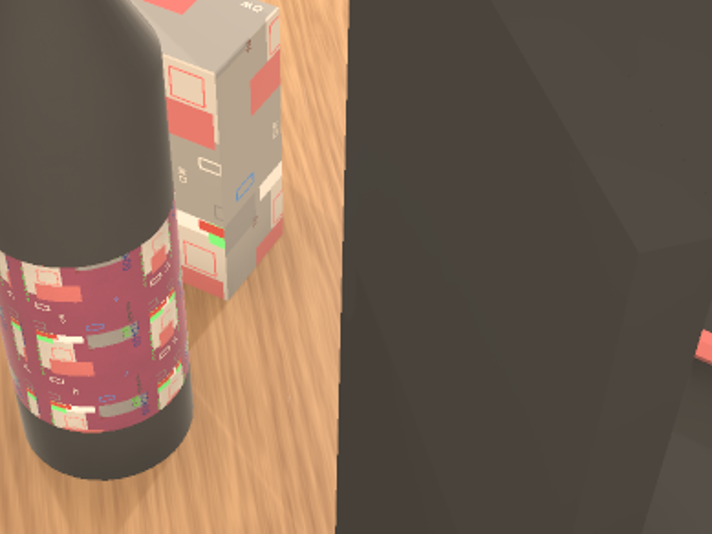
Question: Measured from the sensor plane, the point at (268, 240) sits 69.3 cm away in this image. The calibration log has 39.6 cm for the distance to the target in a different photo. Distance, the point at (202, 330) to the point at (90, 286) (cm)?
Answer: roughly 14.4cm

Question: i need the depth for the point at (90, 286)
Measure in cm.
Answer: roughly 52.5cm

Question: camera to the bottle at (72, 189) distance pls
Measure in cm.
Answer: roughly 49.1cm

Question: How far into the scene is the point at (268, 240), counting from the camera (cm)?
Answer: 69.3cm

